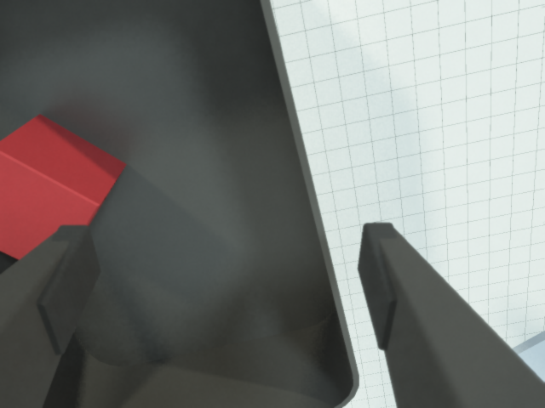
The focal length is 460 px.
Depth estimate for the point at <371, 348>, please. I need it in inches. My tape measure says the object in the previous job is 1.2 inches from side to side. 9 inches
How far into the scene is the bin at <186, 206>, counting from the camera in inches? 8 inches
